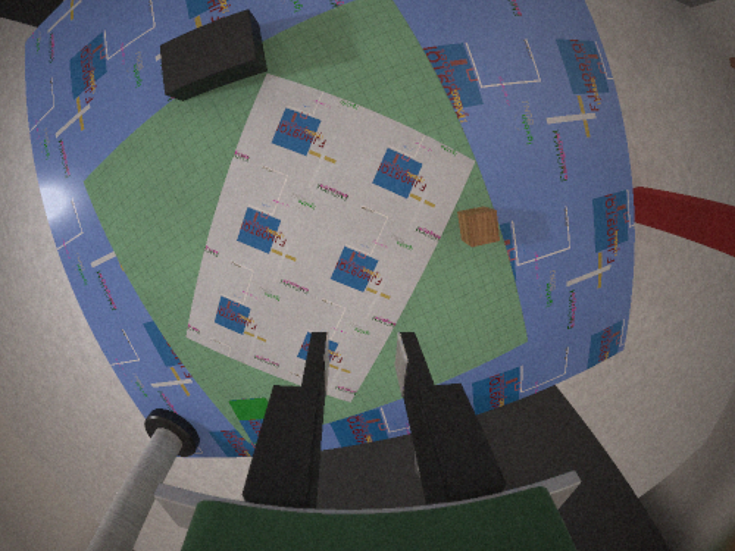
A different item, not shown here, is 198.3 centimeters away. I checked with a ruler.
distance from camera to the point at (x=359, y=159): 26.3 centimeters
